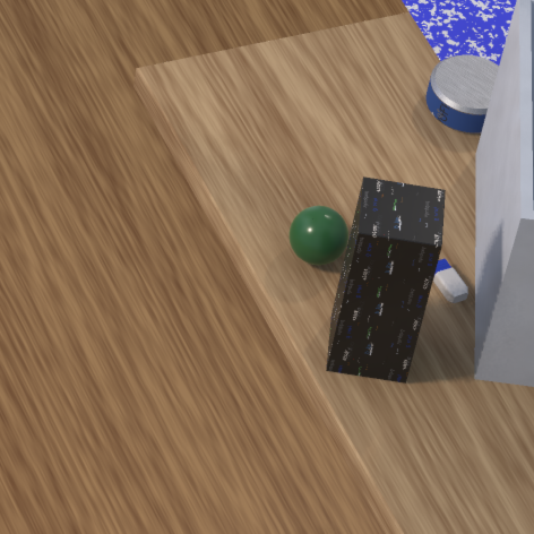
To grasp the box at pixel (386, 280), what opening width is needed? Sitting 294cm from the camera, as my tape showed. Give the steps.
Depth ≈ 294.0 cm (as stated)
Edge pixels: (341, 270), (429, 290)
Size in pixels = √((429 − 341)² + (290 − 270)²) = 90 px
Focal length ≈ 3260 px
Real size = depth × size in pixels ÷ focal length = 294.0 × 90 ÷ 3260 = 8.1 cm
